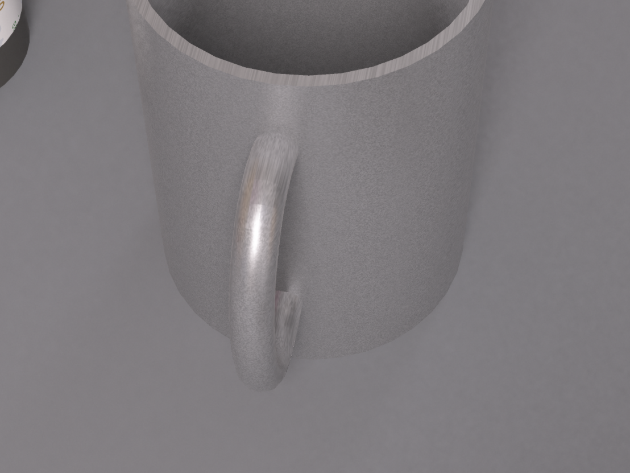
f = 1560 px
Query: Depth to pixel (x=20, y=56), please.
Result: 471 mm
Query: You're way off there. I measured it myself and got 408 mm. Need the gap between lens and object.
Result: 408 mm
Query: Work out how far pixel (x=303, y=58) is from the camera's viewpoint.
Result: 378 mm
